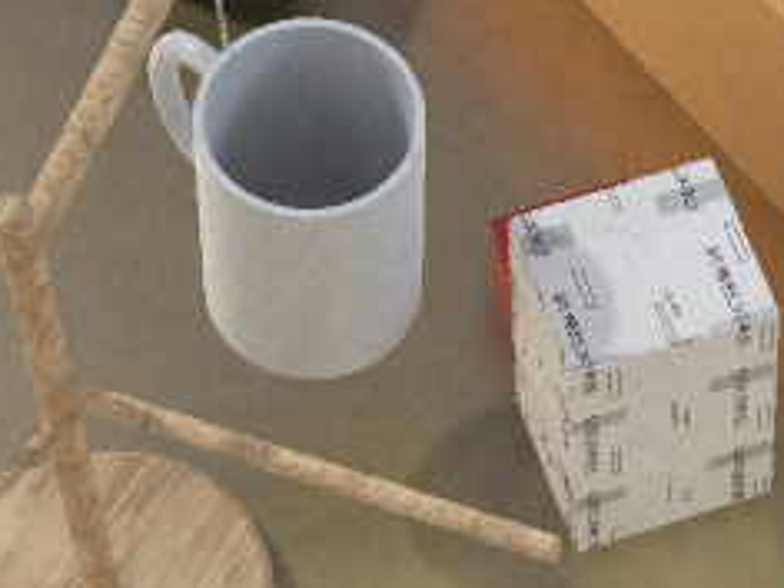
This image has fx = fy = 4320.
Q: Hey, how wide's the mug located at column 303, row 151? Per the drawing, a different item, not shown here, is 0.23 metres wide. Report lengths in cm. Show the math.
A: Depth ≈ 140.8 cm
Endpoints: (199, 211), (423, 185)
Span in the image = √((423 - 199)² + (211 - 185)²) = 226 px
Physical span = depth · span in the image / focal length = 140.8 · 226 / 4320 = 7.4 cm
